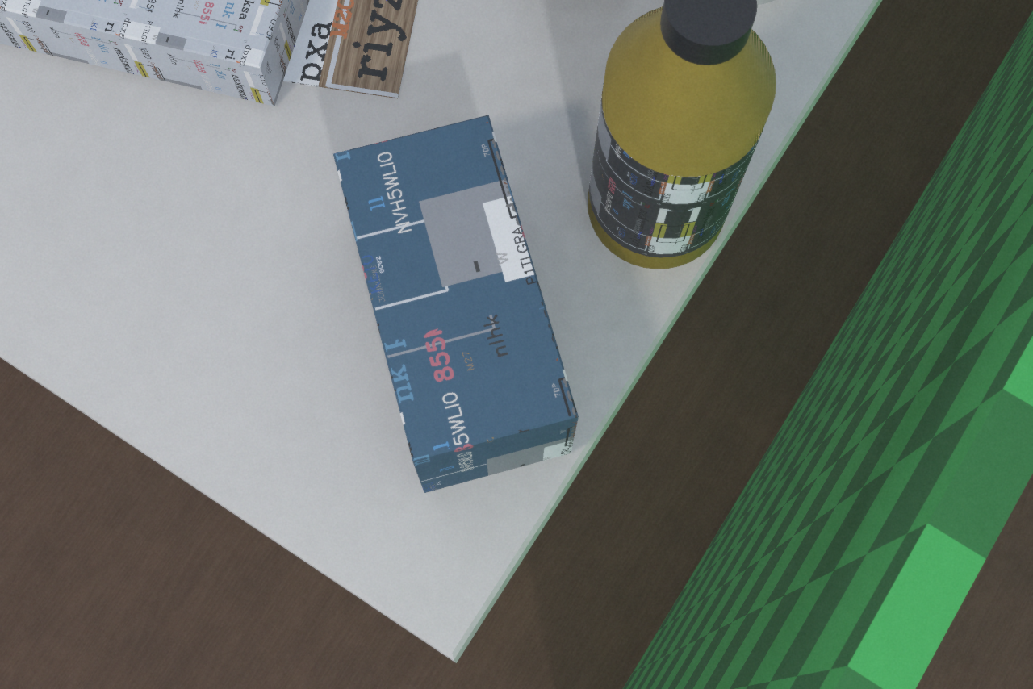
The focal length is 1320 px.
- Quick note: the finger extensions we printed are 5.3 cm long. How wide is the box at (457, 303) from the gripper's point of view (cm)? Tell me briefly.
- The box at (457, 303) has a width of 6.3 cm.
